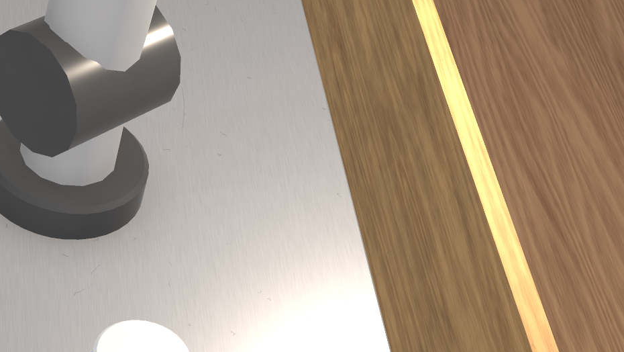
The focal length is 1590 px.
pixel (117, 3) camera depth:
109 cm
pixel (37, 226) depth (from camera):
120 cm
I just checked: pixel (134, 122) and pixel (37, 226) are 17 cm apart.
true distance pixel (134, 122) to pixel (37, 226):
17 cm
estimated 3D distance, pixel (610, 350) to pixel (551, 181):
35 cm
